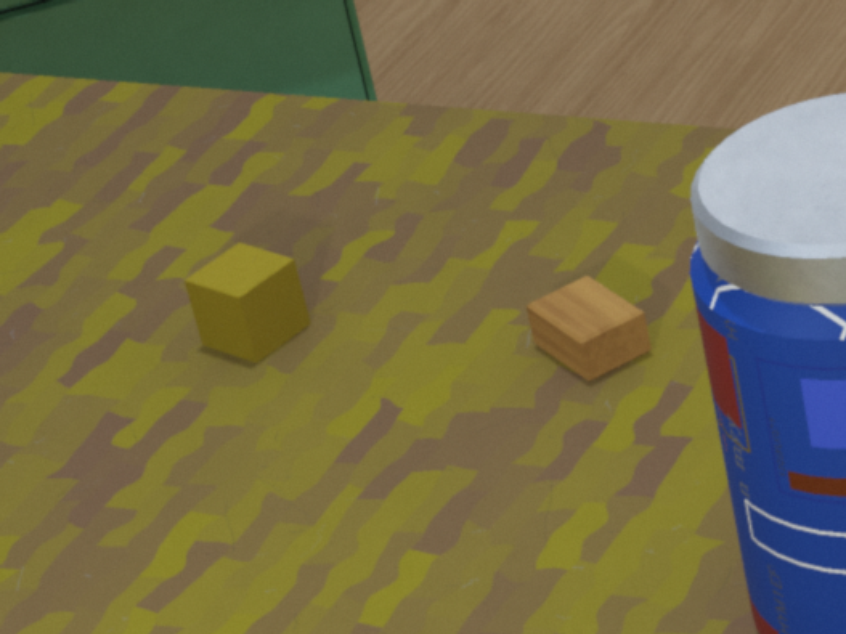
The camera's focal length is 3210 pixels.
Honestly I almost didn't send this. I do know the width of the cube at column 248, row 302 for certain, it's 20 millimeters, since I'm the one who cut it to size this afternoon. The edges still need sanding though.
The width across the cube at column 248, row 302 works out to 20 millimeters.
